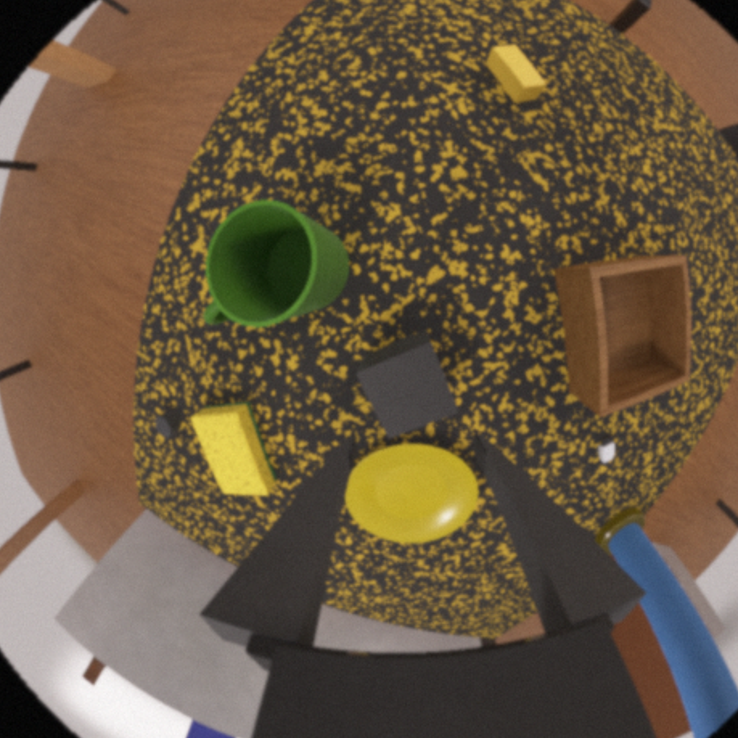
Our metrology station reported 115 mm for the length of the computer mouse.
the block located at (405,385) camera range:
211 mm
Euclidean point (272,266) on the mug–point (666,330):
393 mm
